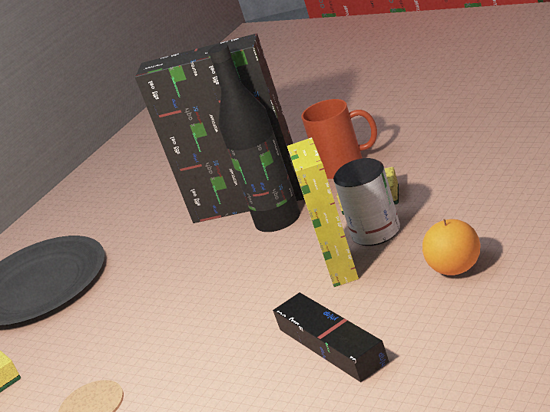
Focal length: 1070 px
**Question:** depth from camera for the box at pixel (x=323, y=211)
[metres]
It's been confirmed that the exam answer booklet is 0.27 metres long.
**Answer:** approx. 1.44 metres

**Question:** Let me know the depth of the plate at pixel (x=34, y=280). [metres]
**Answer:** approx. 1.77 metres

